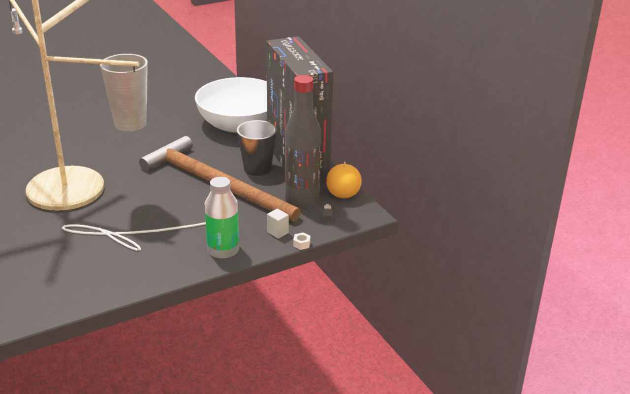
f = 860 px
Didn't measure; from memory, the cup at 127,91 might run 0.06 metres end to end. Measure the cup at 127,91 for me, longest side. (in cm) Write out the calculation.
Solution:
Distance from the camera ~ 139.5 cm
Opposite edges: (123, 53), (123, 130)
Span in pixels = 130 - 53 = 77 px
Real span = distance from the camera * span in pixels / focal length = 139.5 * 77 / 860 = 12.5 cm
